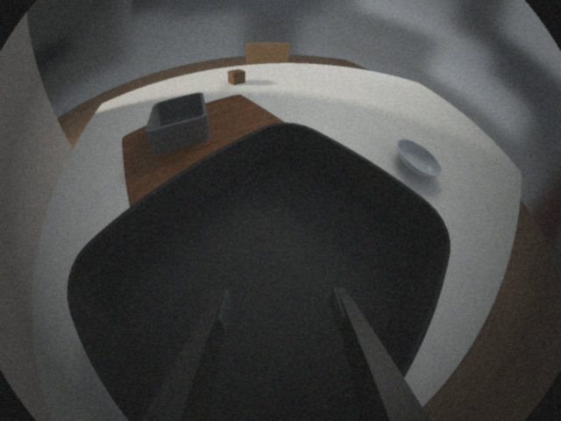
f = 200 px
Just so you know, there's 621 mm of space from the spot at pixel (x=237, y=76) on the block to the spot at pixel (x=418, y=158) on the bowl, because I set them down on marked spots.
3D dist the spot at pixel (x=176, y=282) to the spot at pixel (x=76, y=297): 127 mm
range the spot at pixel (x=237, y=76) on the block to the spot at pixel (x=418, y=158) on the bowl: 621 mm
